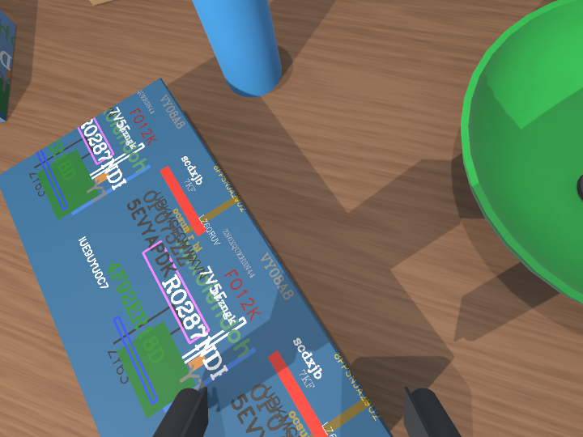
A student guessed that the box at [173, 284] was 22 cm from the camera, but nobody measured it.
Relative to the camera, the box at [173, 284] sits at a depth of 16.7 cm.
